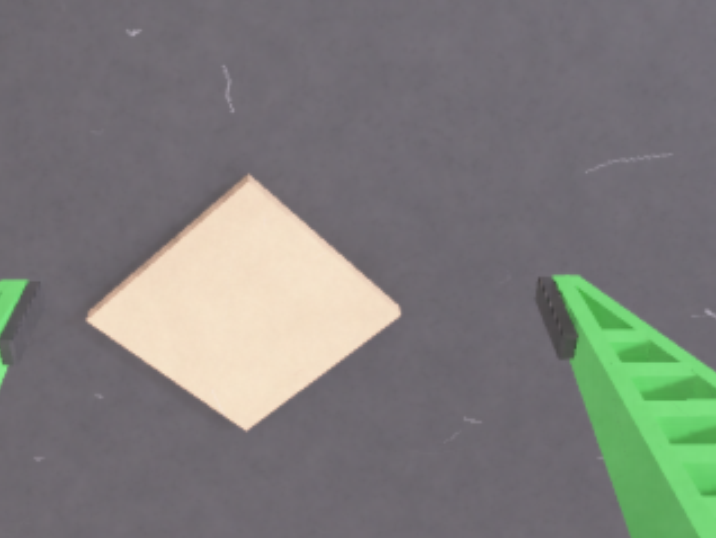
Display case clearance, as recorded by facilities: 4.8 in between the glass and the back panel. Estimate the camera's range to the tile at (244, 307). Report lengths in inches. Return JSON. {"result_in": 8.1}
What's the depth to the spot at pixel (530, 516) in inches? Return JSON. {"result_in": 10.8}
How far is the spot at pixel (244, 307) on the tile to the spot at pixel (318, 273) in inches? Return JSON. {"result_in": 0.8}
